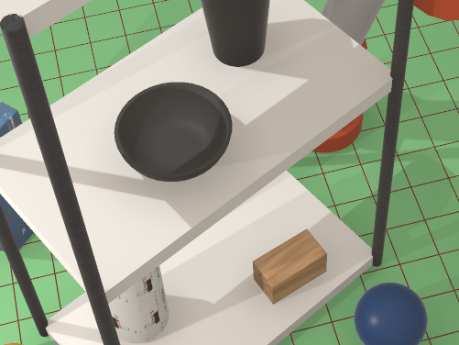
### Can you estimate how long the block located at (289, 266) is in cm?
7.5 cm.

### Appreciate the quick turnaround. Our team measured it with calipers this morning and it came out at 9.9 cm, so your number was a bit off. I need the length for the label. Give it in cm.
9.9 cm.

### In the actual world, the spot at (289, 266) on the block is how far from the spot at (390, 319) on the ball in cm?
15.8 cm.

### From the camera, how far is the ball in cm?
140 cm.

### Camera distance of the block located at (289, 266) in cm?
147.1 cm.

